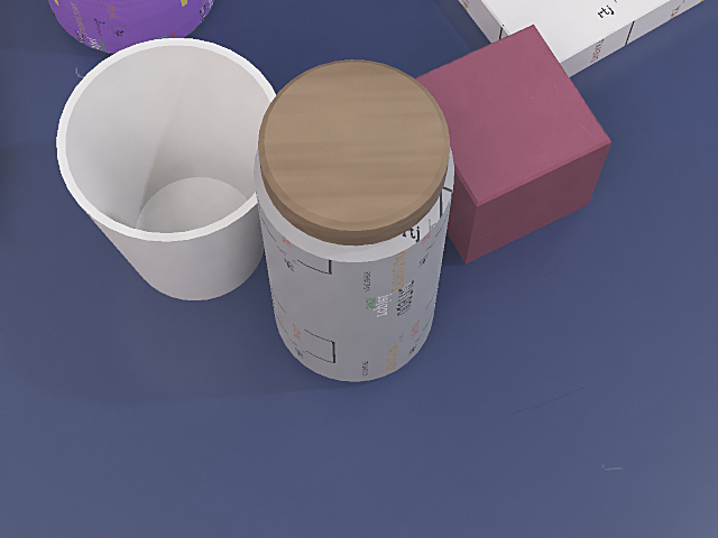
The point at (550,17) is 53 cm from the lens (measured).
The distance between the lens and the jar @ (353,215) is 37.2 cm.
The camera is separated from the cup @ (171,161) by 51 cm.
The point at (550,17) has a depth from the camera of 53 cm.
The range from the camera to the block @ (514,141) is 47.2 cm.
